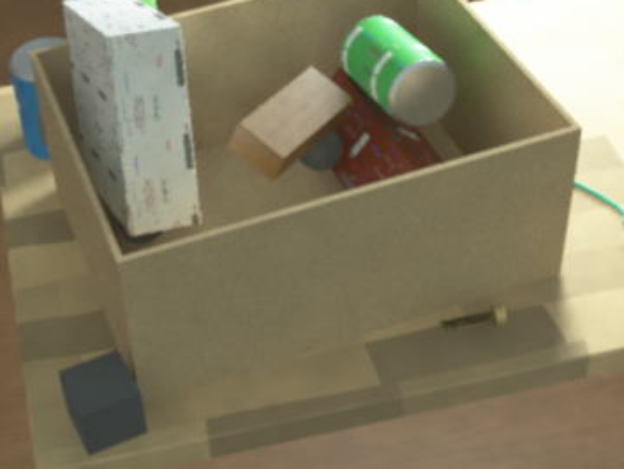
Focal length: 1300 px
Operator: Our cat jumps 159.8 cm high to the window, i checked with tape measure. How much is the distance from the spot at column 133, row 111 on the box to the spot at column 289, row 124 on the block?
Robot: 16.8 cm
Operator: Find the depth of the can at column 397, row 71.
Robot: 115.9 cm
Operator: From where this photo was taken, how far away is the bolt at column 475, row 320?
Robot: 115.1 cm
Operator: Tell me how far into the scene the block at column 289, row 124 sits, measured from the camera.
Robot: 115.8 cm
